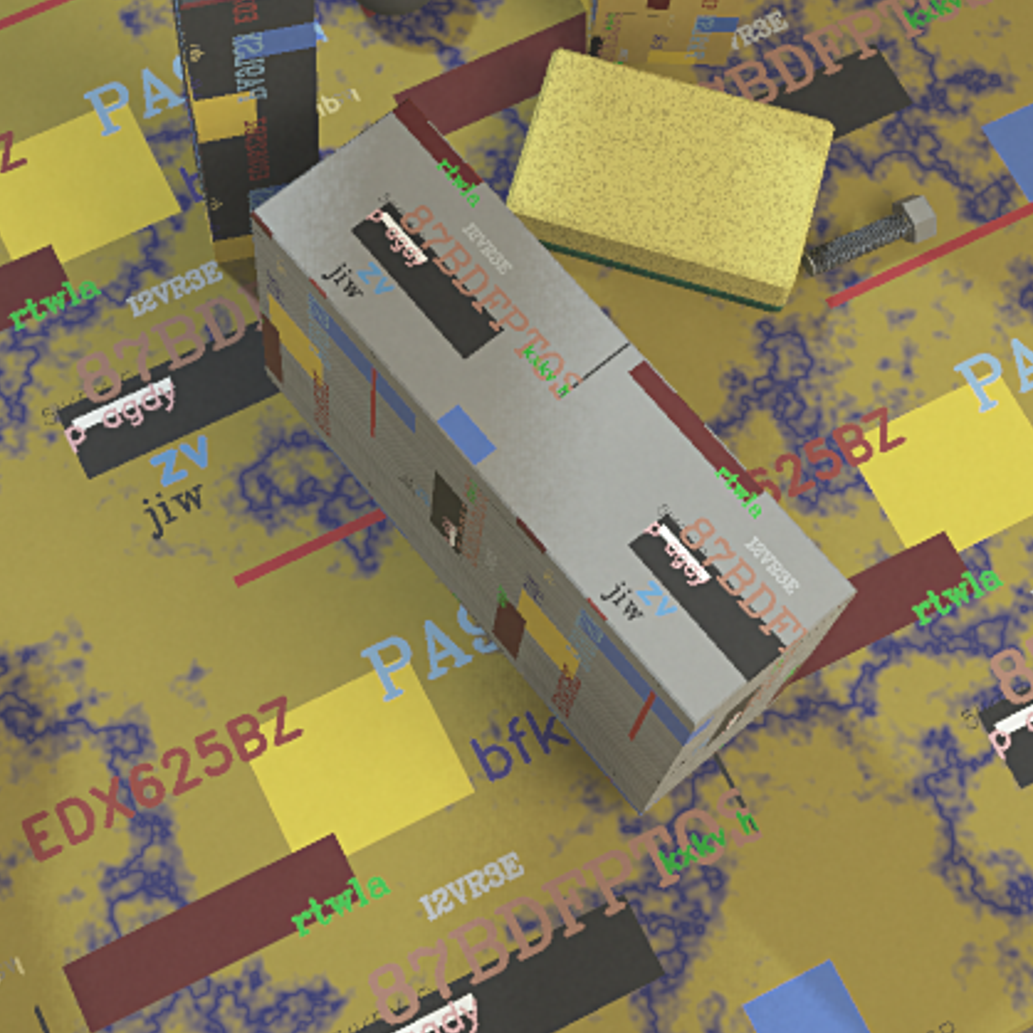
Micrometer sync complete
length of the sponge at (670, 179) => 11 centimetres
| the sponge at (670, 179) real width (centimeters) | 7.6 |
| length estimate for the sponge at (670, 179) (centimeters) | 11 |
